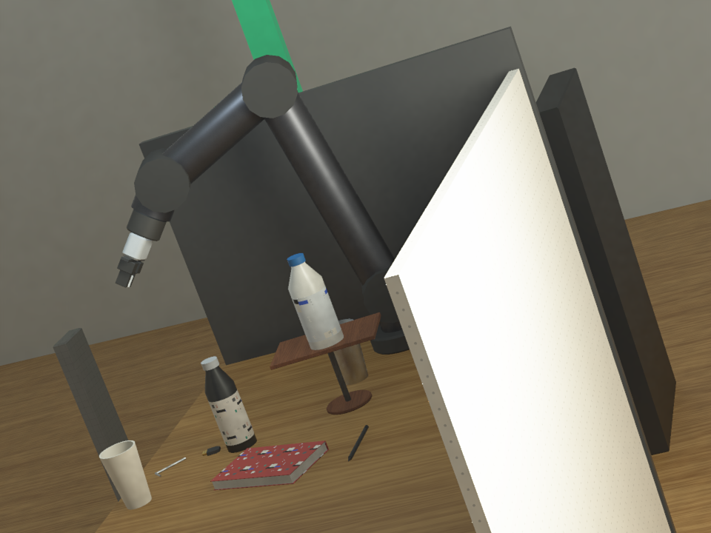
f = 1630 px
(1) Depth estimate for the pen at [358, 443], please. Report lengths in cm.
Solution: 273 cm
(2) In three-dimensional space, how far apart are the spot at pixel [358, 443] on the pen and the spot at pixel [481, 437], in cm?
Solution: 56 cm
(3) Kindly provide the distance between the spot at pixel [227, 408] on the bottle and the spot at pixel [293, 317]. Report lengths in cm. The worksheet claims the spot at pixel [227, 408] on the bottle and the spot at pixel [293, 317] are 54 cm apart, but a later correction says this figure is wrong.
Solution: 57 cm
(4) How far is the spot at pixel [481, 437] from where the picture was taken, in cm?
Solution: 220 cm
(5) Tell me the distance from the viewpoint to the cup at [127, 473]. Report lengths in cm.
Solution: 280 cm
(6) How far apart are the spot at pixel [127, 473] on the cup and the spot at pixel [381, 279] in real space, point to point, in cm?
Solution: 63 cm
